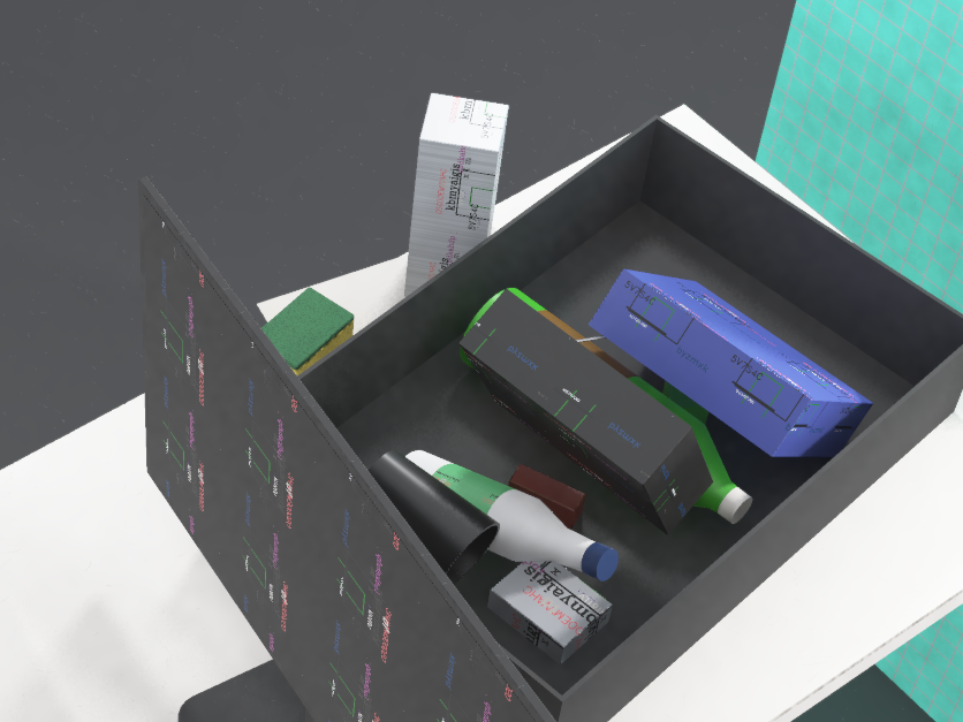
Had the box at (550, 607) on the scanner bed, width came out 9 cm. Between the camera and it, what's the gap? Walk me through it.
Real size ≈ 9.0 cm (from the question)
Endpoints: (509, 573), (589, 637)
Apparent size = √((589 - 509)² + (637 - 573)²) = 102 px
Focal length ≈ 2310 px
Depth = focal length · real size / apparent size = 2310 · 9.0 / 102 = 203.8 cm
